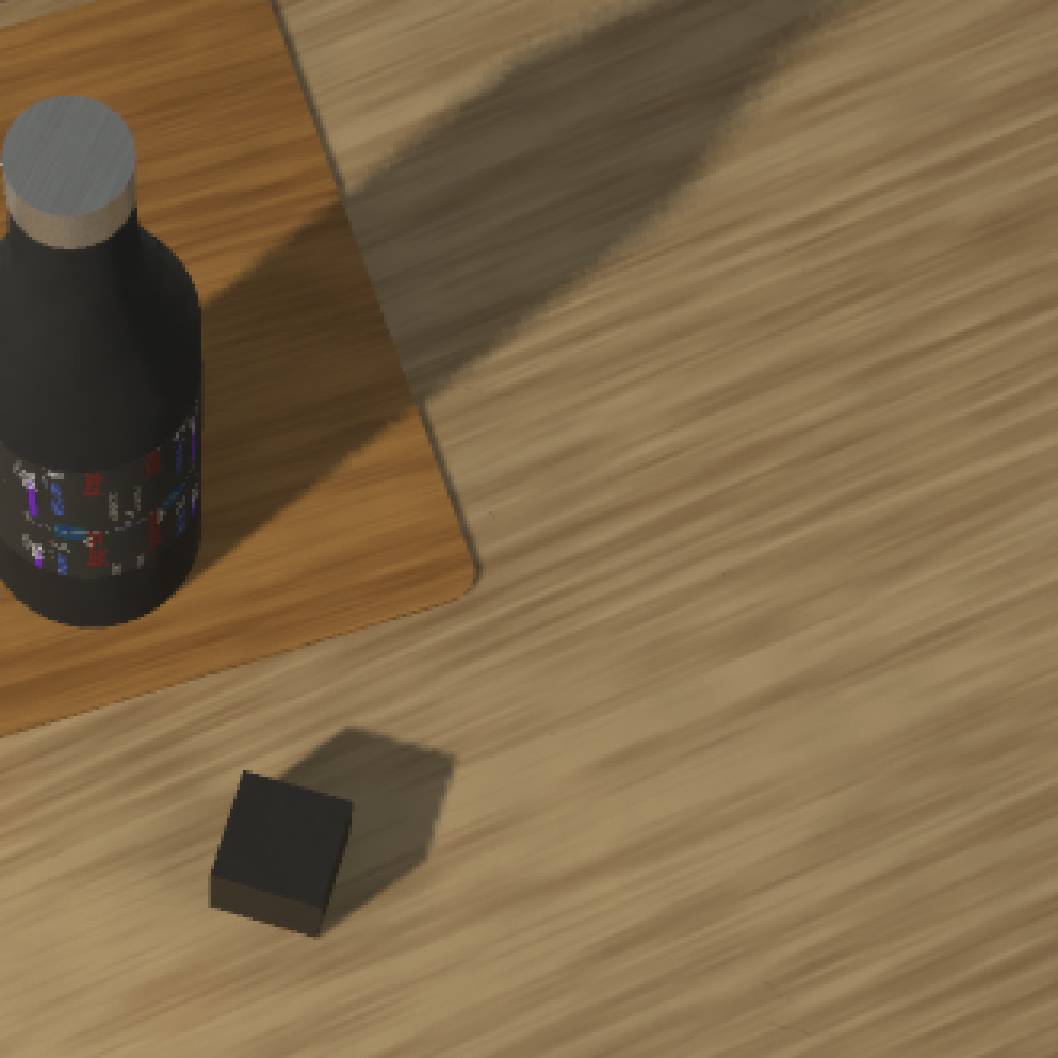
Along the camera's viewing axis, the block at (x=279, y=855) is 108.1 cm out.
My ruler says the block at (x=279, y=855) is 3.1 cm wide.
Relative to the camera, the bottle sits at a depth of 98.1 cm.
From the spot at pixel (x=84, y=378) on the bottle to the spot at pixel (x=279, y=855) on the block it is 16 cm.
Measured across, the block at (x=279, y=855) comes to 3.1 cm.
